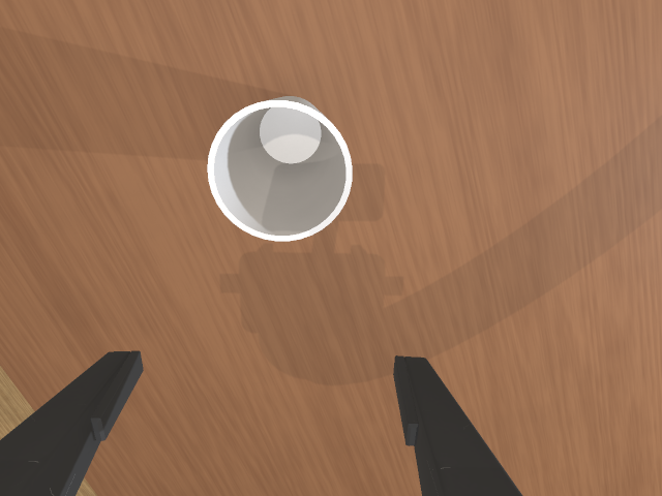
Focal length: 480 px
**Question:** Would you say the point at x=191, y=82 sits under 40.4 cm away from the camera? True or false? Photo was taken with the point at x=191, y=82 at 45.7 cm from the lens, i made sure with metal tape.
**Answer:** false

